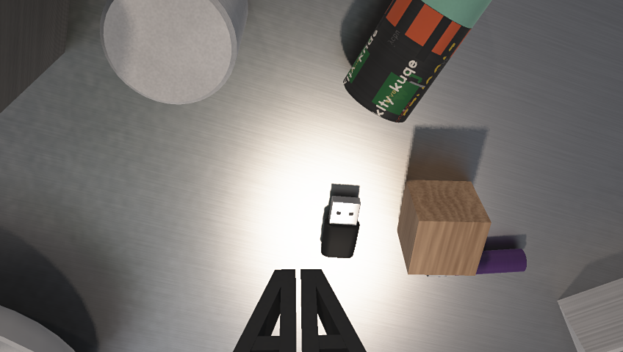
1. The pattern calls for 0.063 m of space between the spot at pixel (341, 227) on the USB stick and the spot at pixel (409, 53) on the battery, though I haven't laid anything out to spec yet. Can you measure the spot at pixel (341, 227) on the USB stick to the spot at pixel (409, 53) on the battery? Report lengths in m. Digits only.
0.087
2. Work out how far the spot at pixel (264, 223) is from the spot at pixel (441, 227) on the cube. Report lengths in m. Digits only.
0.077
